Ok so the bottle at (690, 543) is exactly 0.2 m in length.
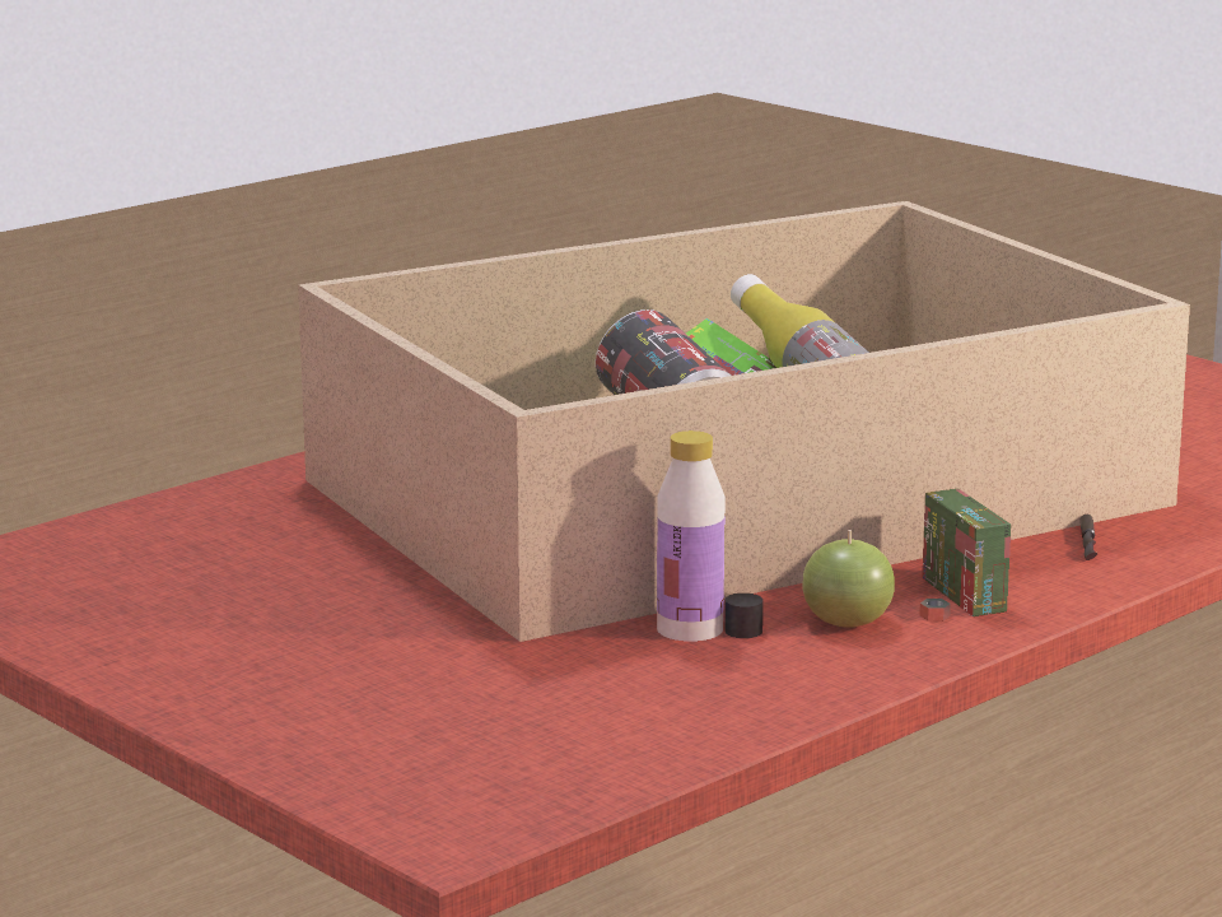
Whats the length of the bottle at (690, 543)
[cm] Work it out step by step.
True span = 20.0 cm (your figure)
Answer: 20.0 cm
